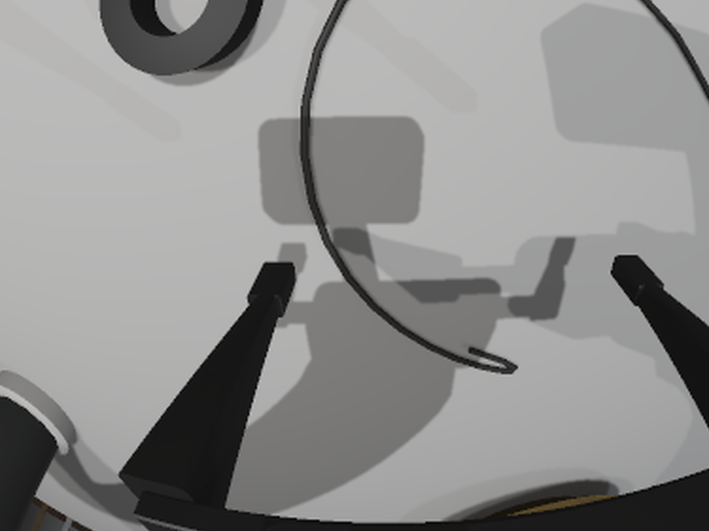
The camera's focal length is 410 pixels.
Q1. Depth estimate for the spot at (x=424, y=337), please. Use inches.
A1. 7.9in.

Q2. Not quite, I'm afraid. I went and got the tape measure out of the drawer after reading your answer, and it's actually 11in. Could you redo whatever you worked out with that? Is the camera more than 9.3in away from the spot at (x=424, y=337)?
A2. Yes.

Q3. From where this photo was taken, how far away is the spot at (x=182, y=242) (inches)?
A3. 9.8in.

